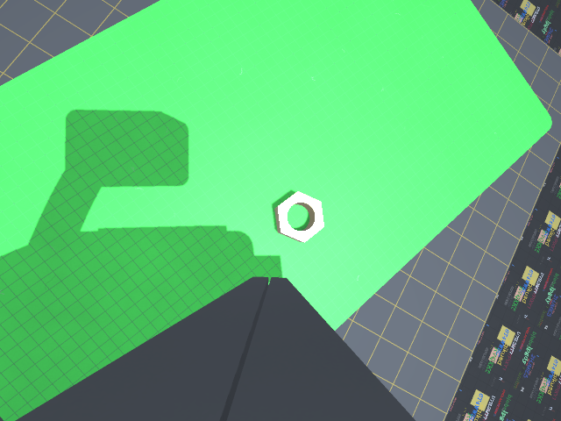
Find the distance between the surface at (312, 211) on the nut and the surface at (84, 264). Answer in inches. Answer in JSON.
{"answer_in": 6.2}
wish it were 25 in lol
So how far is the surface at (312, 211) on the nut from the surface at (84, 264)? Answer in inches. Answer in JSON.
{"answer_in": 6.2}
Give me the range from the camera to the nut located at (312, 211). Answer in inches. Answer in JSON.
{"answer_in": 8.8}
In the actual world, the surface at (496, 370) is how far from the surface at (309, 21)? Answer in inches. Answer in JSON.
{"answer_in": 51.2}
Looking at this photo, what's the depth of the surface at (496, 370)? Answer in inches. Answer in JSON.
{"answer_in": 40.6}
